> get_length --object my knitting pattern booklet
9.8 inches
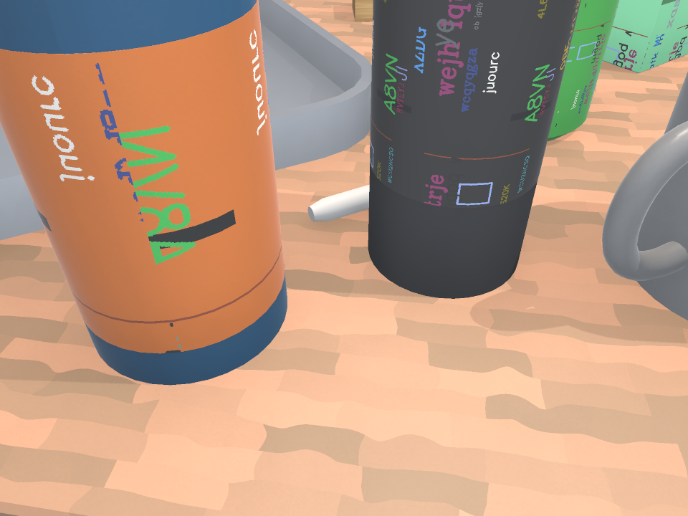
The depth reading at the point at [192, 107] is 5.1 inches.
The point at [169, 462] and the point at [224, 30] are 4.5 inches apart.
